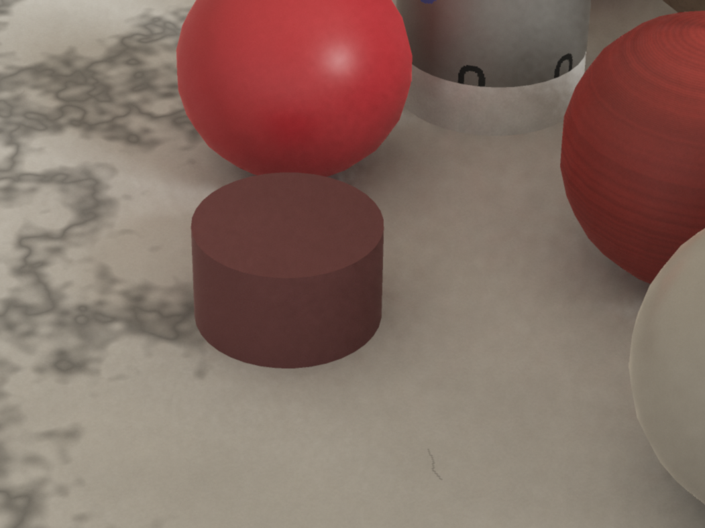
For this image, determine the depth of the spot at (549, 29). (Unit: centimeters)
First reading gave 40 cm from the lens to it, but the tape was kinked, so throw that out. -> 52.6 cm.
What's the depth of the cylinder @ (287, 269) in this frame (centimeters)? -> 44.3 cm.
